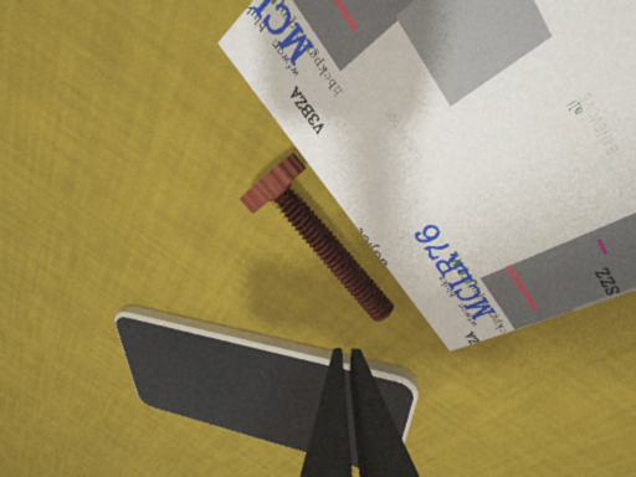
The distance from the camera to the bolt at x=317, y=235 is 11.2cm.
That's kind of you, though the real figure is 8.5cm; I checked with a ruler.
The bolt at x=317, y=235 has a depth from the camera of 8.5cm.
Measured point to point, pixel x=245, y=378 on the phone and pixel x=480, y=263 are 9.7cm apart.
